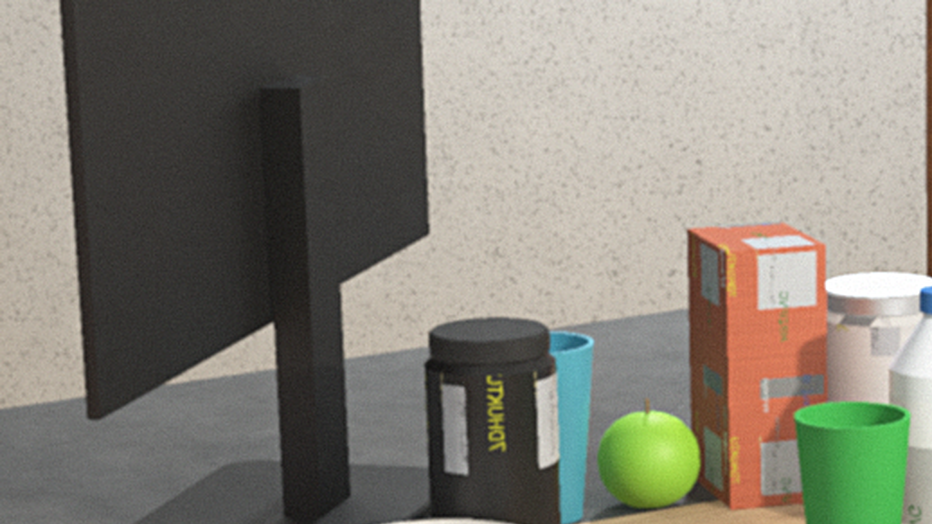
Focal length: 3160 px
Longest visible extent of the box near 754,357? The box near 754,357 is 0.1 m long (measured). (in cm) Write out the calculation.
Physical span ~ 10.0 cm (from the question)
There's nothing to calculate: the length is 10.0 cm.
